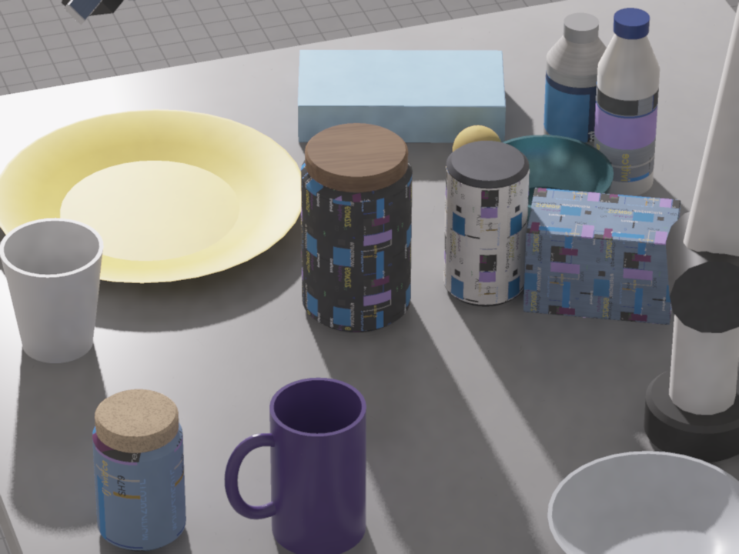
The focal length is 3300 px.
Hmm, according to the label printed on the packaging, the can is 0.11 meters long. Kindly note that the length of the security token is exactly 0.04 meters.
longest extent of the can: 0.11 meters.
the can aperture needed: 0.05 meters.
